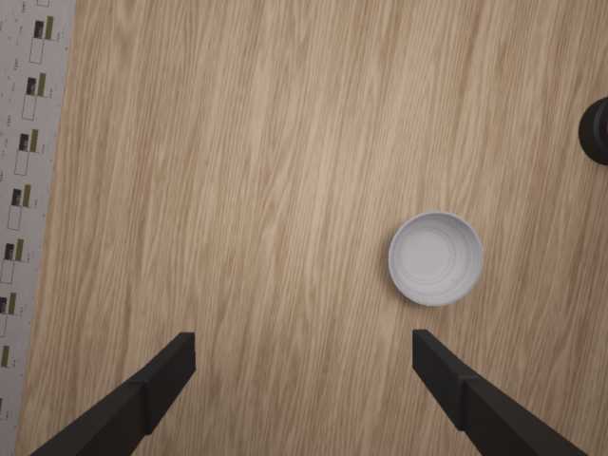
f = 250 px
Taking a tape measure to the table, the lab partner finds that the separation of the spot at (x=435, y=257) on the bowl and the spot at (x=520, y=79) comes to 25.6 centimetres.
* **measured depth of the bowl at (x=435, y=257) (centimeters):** 33.1
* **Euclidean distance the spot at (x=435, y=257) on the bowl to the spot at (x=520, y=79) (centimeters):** 25.6
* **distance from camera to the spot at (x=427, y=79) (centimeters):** 32.6
